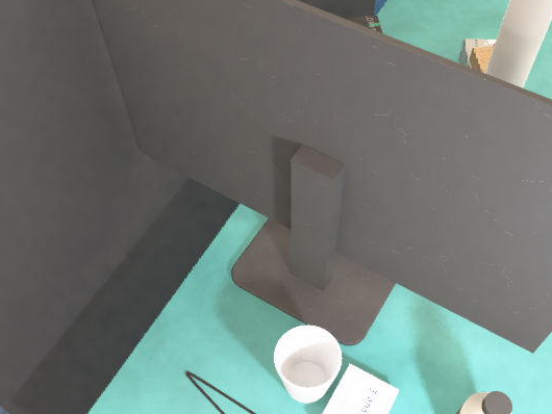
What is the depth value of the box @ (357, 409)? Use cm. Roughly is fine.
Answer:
Maybe 78 centimetres.
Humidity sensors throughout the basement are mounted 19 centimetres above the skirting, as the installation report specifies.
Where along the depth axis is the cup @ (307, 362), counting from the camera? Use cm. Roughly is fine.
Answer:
About 85 centimetres.
